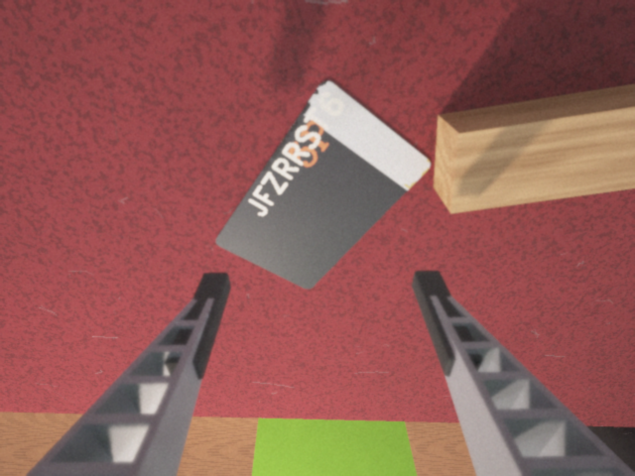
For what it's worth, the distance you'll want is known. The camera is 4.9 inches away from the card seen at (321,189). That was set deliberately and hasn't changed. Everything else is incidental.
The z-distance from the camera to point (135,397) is 2.8 inches.
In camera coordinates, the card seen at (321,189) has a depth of 4.9 inches.
